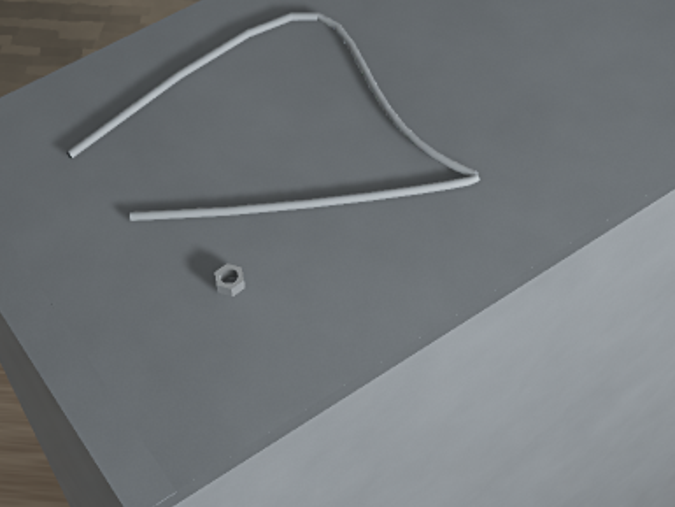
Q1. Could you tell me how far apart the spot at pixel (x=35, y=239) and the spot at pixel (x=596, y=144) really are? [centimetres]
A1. 21.3

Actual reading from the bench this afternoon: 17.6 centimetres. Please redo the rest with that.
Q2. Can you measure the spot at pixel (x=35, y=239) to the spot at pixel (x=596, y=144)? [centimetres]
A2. 17.6

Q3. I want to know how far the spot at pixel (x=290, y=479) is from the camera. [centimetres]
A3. 36.8

